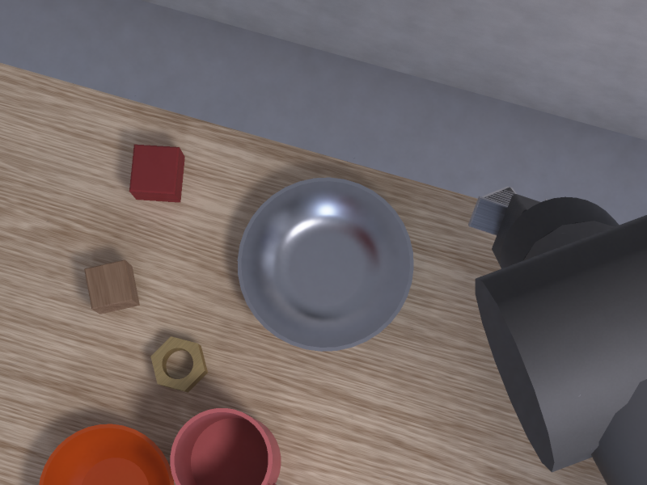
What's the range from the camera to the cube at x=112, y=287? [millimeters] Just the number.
1011

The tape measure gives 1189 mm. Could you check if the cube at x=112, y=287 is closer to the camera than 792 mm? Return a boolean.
false

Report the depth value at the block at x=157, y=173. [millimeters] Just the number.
1206

